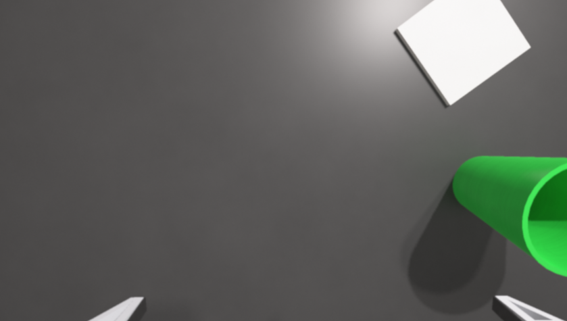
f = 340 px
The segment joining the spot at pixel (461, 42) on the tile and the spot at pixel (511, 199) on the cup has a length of 14 cm.
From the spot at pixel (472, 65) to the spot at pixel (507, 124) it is 6.1 cm.
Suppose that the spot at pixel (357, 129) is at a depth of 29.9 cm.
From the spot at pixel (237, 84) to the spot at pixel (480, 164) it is 20.9 cm.
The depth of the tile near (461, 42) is 28.3 cm.
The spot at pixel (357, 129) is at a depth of 29.9 cm.
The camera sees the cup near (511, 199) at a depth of 21 cm.
